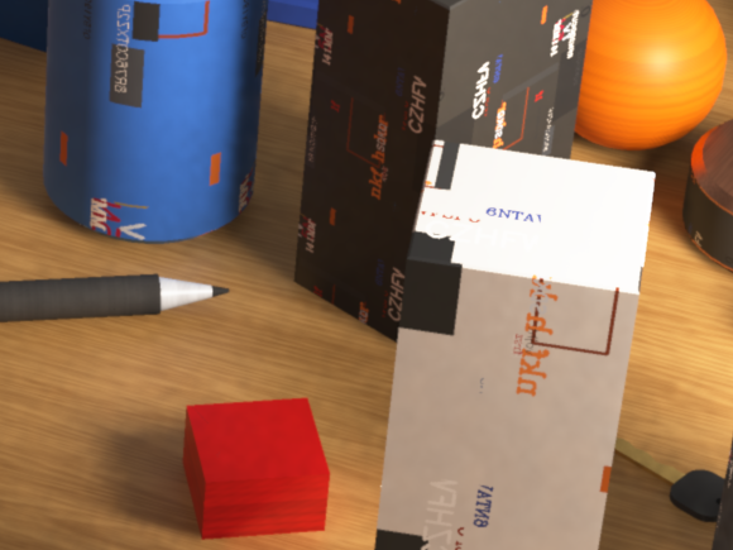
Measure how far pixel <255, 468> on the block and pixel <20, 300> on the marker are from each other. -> They're about 0.144 m apart.
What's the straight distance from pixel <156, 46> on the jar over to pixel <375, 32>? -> roughly 0.095 m
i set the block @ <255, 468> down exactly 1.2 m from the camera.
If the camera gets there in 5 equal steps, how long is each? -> That would be 0.24 m.
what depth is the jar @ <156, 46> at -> Depth: 1.284 m.
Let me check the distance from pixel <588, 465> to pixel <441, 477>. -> Straight line: 0.046 m.
